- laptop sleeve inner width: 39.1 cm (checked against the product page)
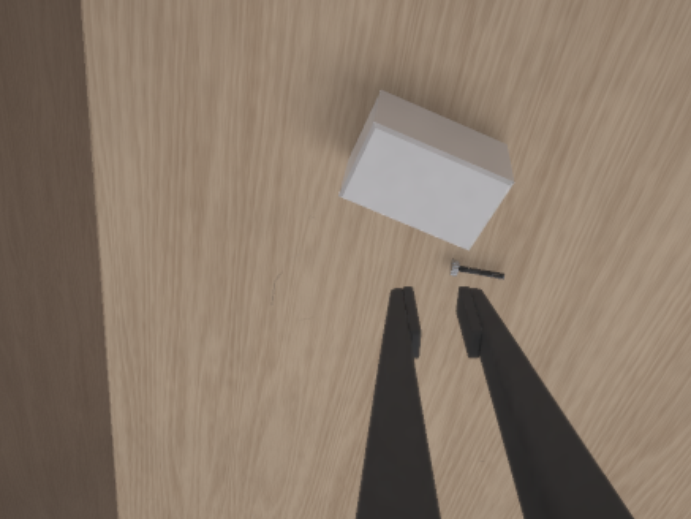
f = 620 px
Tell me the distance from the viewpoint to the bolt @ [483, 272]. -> 26.7 cm
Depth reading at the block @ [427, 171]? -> 21 cm
